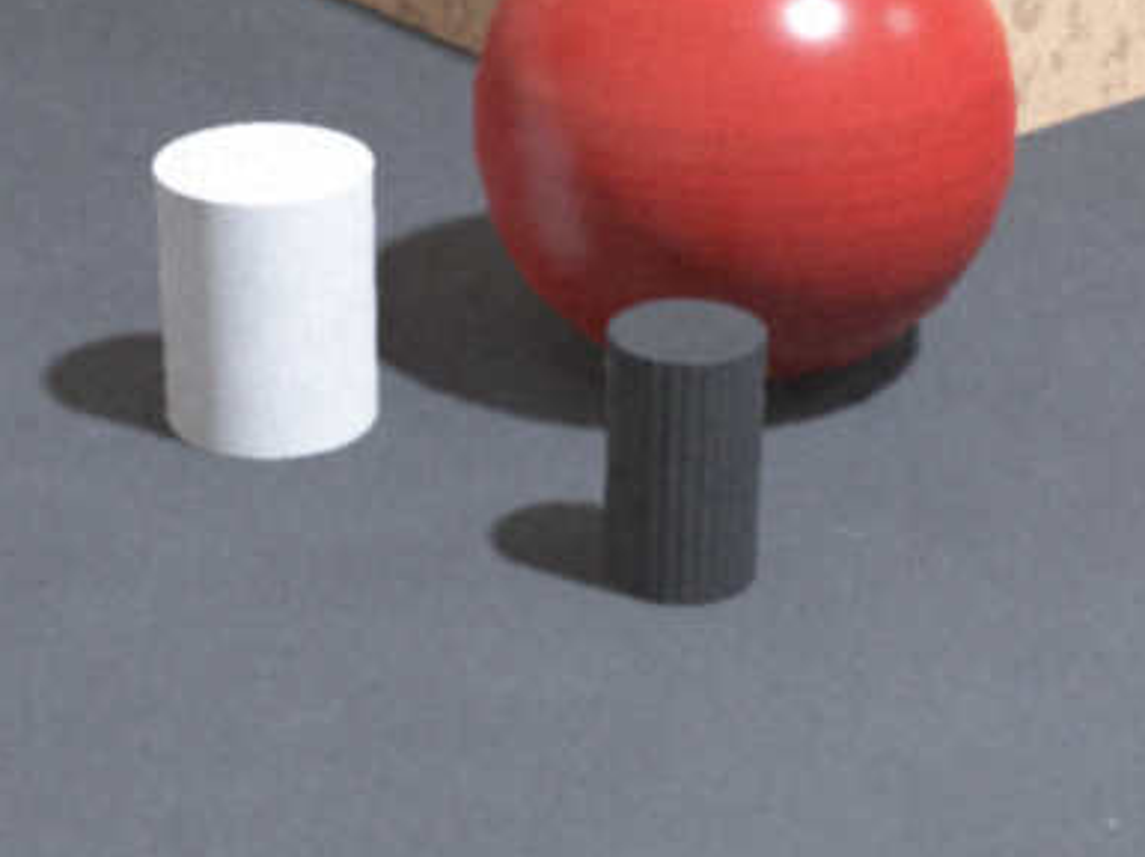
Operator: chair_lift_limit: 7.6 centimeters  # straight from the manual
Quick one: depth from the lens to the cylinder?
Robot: 37.7 centimeters
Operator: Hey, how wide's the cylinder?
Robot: 2.6 centimeters
